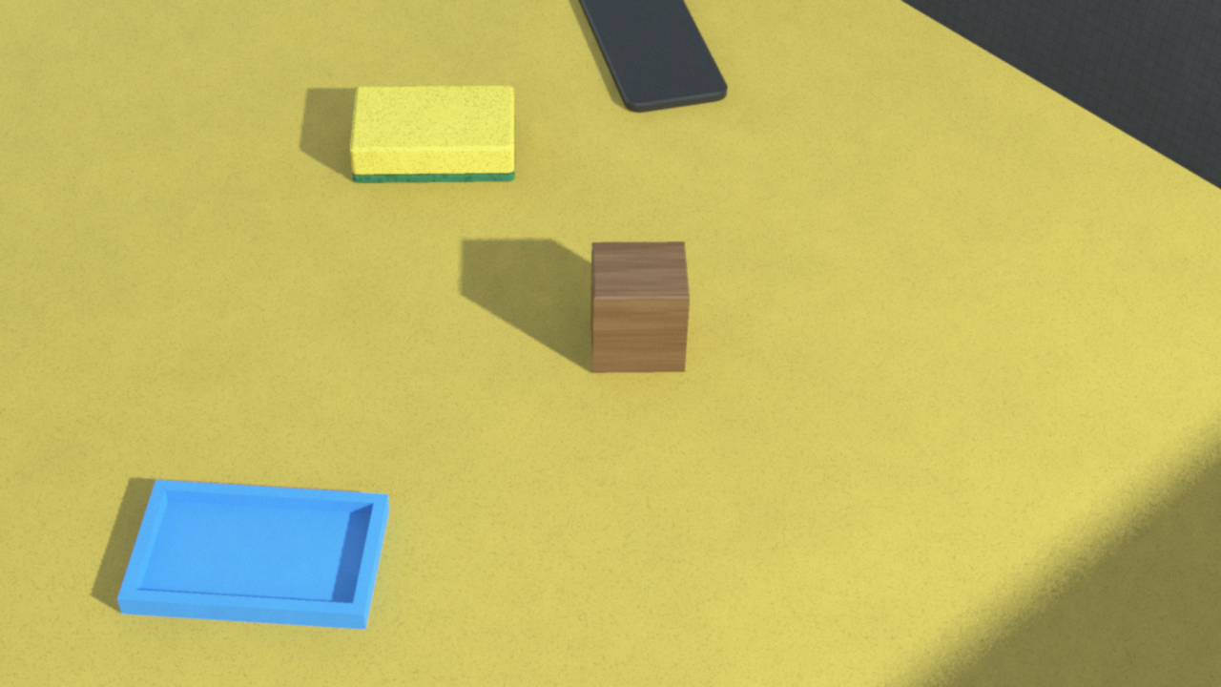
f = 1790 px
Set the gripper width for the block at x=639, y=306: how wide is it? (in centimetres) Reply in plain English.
Somewhere near 5.2 cm.
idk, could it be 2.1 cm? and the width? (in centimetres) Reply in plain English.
I'd estimate 5.2 cm.
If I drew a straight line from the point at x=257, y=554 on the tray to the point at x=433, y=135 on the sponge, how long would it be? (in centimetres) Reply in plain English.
Roughly 31.2 cm in a straight line.
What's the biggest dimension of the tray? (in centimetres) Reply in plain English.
Around 12 cm, longest side.
